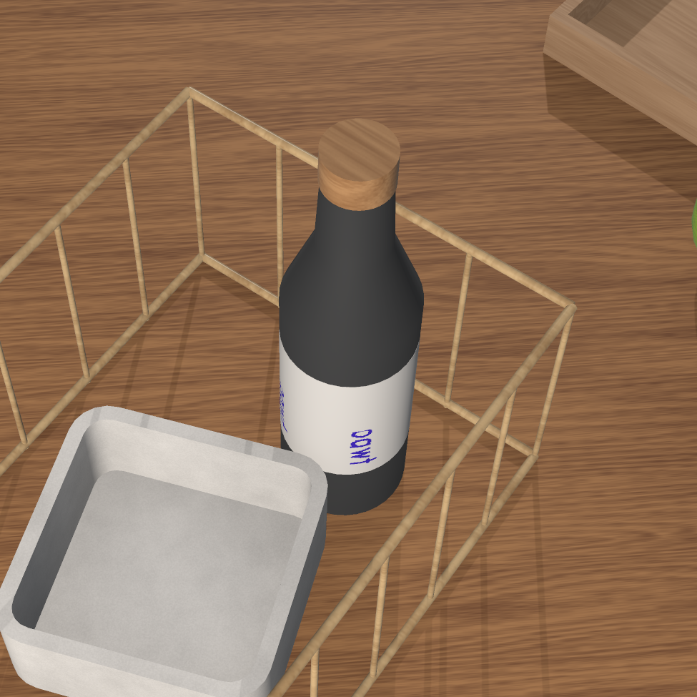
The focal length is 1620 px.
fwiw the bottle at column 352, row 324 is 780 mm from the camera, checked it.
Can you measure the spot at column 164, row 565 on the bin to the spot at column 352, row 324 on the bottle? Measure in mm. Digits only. 213
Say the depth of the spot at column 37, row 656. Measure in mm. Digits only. 829
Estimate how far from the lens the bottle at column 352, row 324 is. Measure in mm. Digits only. 780
